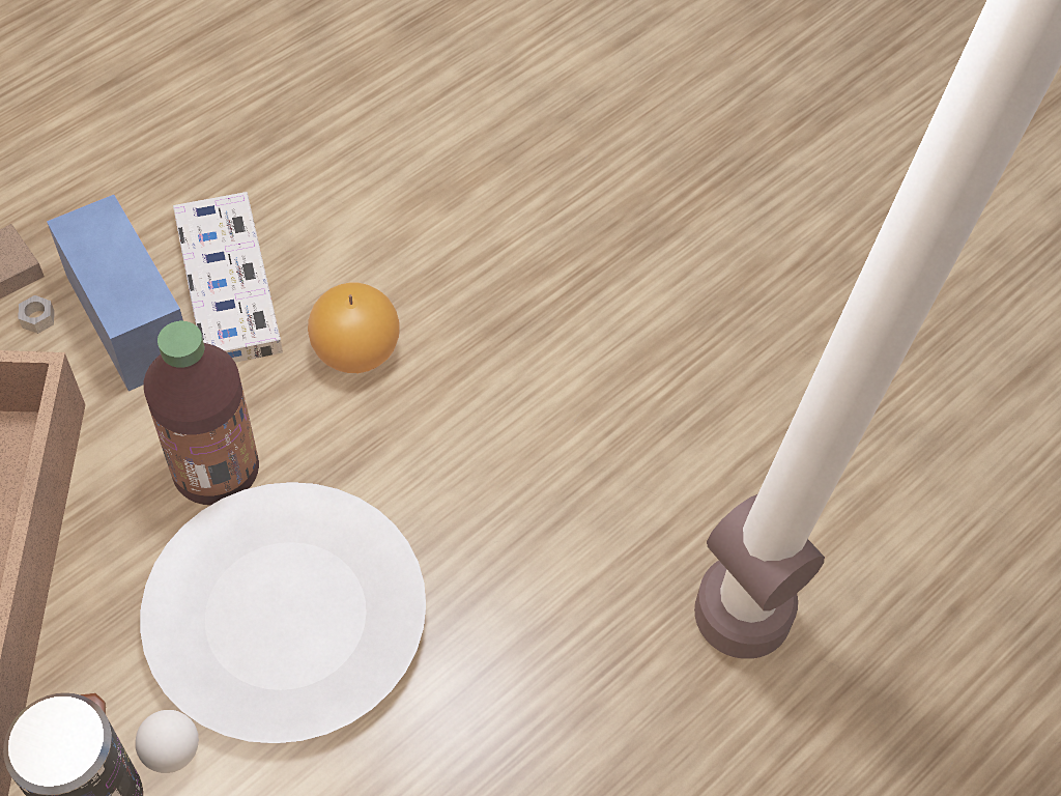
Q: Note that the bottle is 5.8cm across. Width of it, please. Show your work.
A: Actual span ≈ 5.8 cm, as given
No estimate is needed, so the answer is 5.8 cm.
